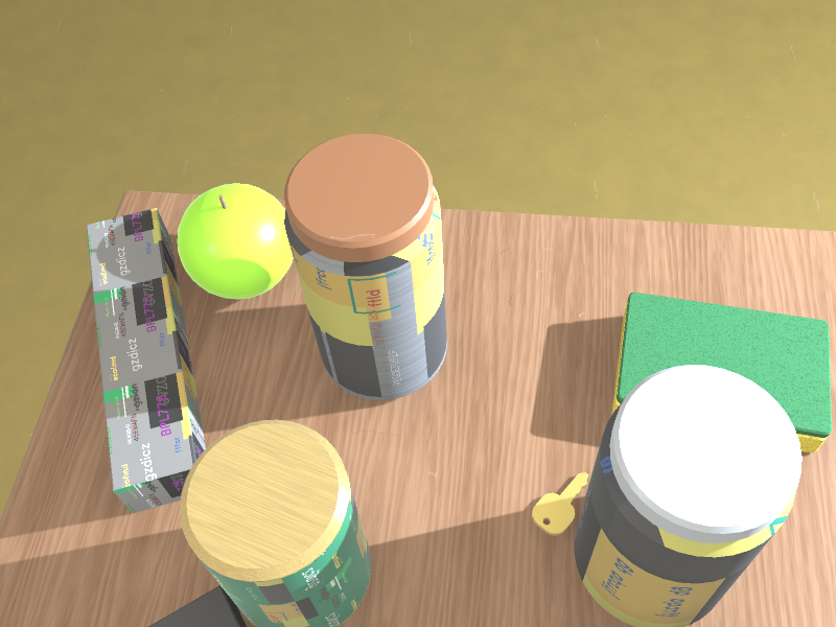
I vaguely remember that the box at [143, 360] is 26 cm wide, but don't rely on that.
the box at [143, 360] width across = 5 cm
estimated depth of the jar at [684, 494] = 35 cm
